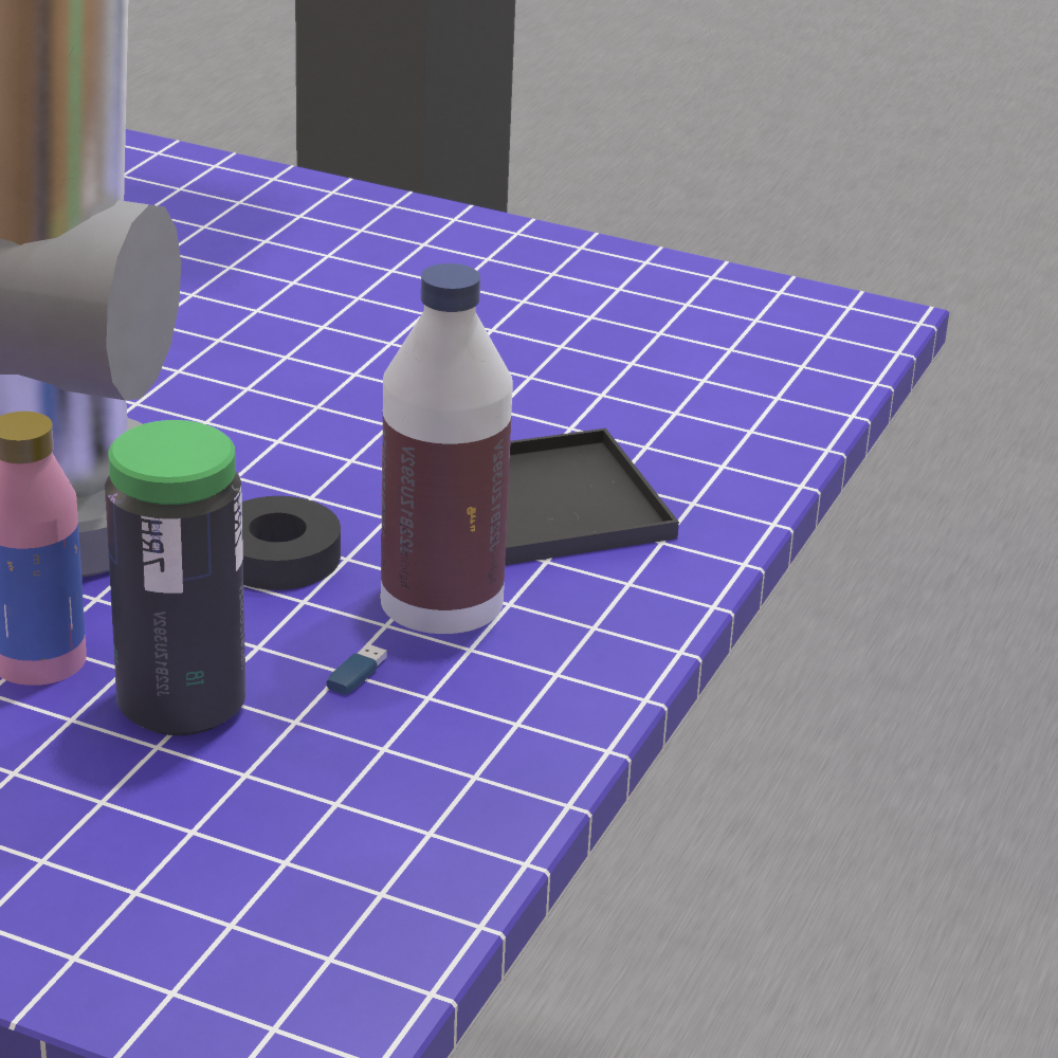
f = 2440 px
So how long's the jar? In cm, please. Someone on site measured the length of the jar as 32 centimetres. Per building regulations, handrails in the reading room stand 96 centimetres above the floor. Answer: 32 centimetres, as you mentioned.
